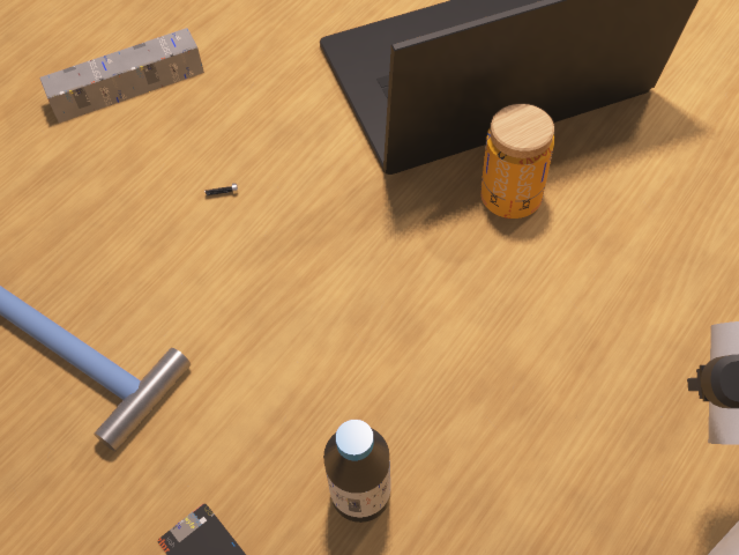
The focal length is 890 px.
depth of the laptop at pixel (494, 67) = 0.91 meters
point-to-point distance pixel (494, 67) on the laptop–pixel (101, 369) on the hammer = 0.5 meters
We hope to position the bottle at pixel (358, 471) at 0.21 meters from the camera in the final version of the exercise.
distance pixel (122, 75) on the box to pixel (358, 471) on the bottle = 0.6 meters
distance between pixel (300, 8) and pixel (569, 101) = 0.39 meters
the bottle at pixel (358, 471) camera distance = 0.73 meters
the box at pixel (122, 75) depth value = 1.08 meters
